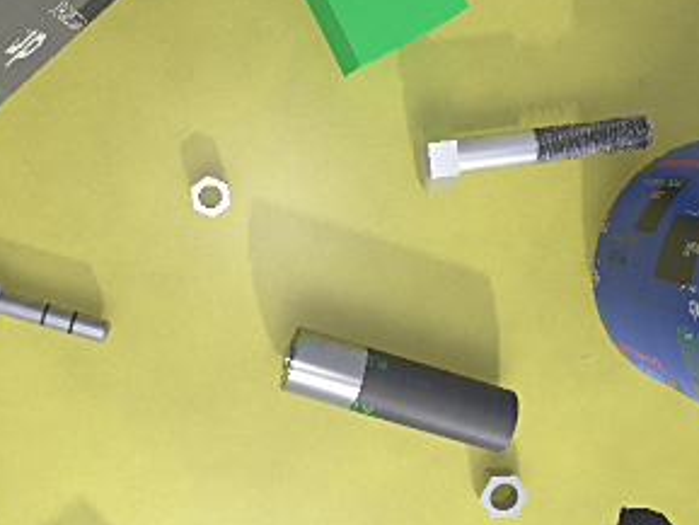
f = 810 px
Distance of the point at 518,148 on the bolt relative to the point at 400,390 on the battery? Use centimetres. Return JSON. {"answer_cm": 7.2}
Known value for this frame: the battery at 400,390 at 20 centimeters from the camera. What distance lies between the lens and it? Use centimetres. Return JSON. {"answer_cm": 20}
